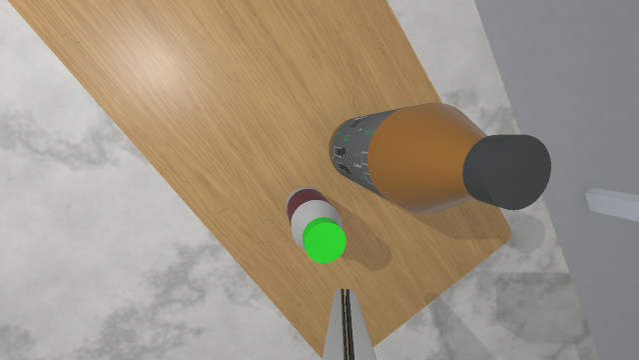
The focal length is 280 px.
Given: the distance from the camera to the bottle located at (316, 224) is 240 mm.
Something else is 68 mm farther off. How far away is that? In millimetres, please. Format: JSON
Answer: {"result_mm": 308}
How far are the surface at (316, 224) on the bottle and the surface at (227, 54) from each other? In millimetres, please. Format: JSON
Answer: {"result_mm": 230}
